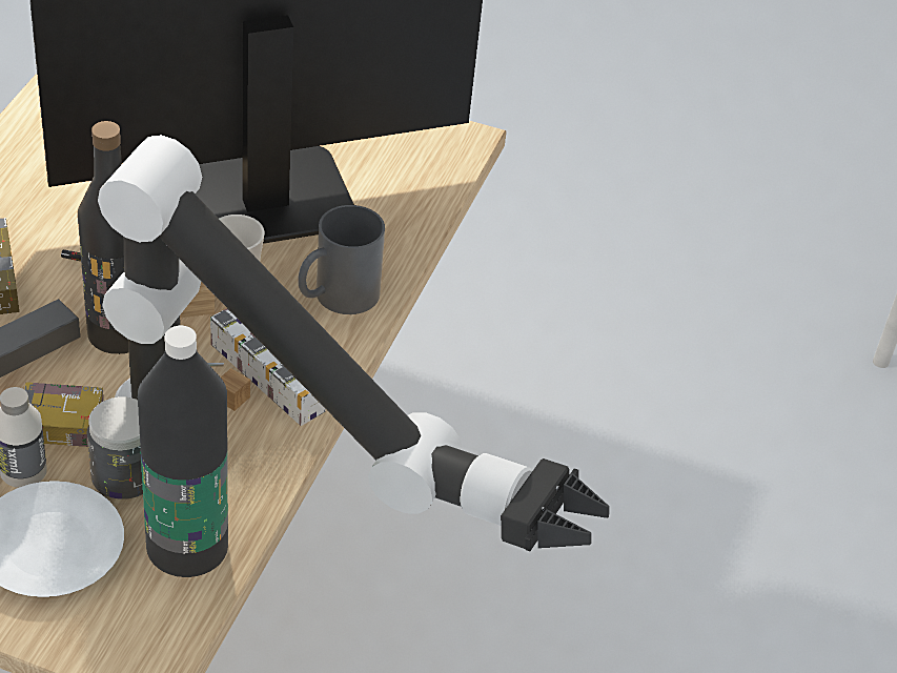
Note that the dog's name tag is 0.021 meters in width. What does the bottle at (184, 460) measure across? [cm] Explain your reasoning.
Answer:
Distance from the camera ≈ 180.9 cm
Endpoints: (140, 452), (226, 451)
Span in pixels = √((226 − 140)² + (452 − 451)²) = 86 px
Focal length ≈ 1820 px
Real span = distance from the camera × span in pixels ÷ focal length = 180.9 × 86 ÷ 1820 = 8.5 cm
